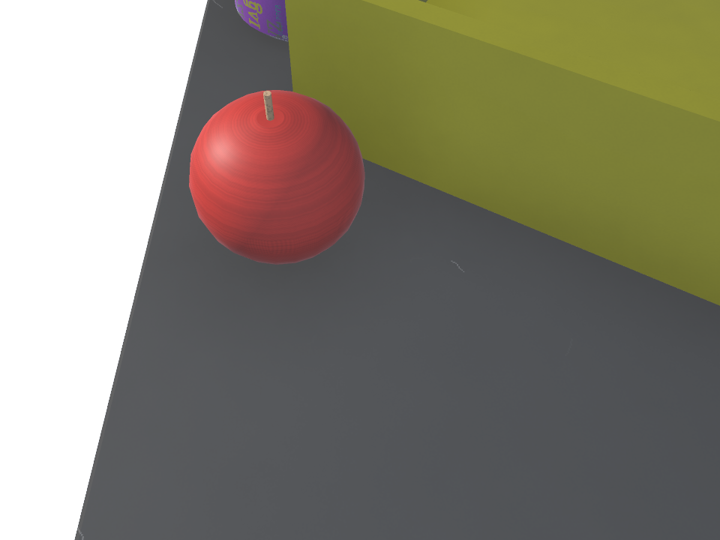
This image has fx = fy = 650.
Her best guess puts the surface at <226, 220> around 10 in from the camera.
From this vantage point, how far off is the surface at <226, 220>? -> The depth is 8.4 in.
